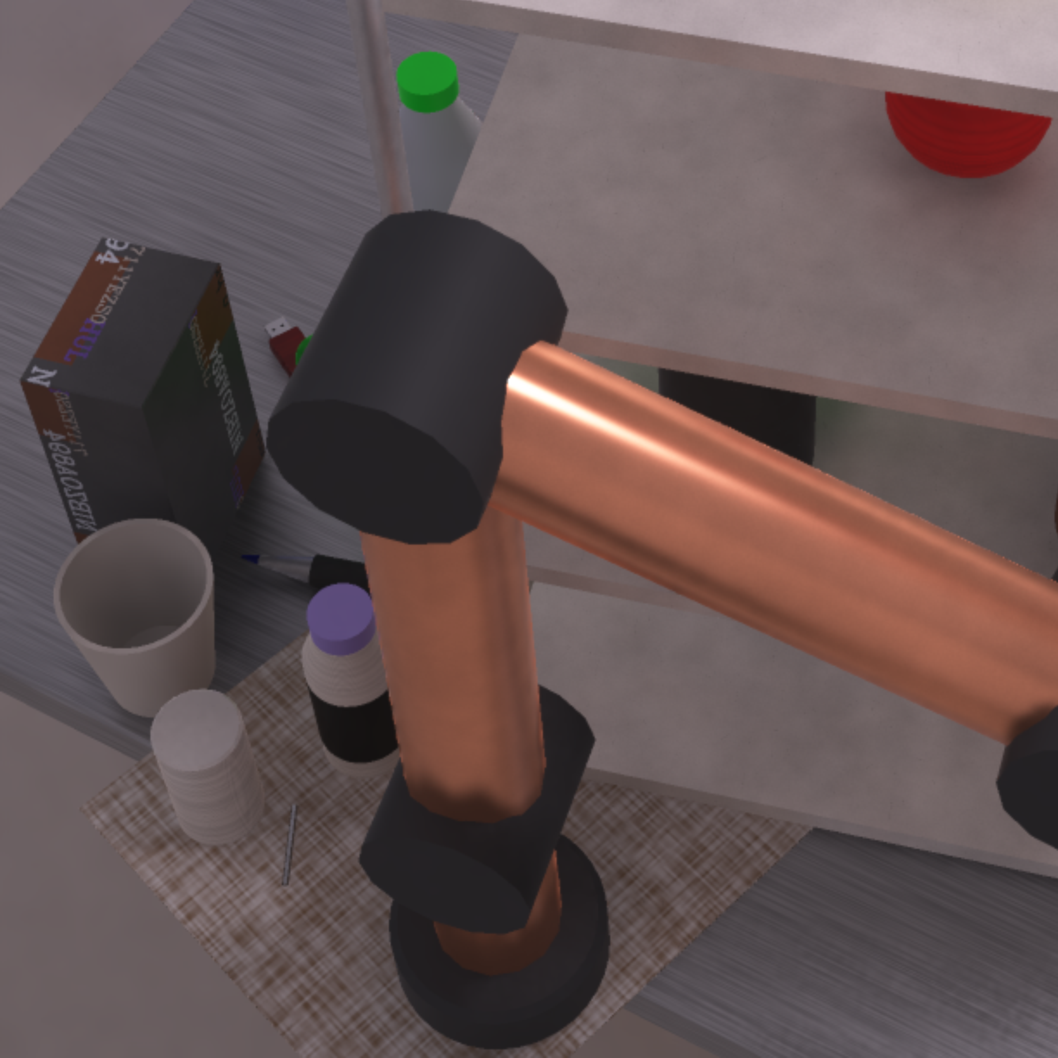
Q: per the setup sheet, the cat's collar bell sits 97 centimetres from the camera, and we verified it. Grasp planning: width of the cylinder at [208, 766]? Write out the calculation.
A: Depth: about 114.0 cm
Opposite edges: (164, 782), (251, 753)
Size in the image = sqrt((251 - 164)^2 + (782 - 753)^2) = 92 px
Focal length: about 2510 px
Physical size = depth * size in the image / focal length = 114.0 * 92 / 2510 = 4.2 cm
